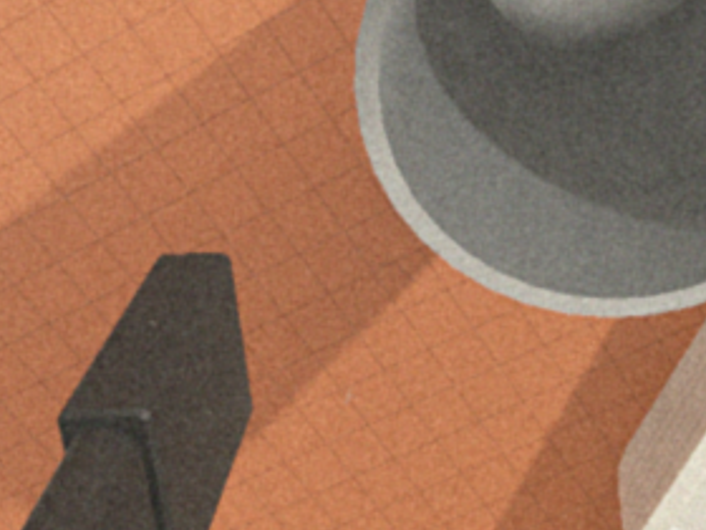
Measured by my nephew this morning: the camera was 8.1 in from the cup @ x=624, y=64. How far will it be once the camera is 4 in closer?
4.1 in
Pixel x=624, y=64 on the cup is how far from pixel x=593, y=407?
3.6 in
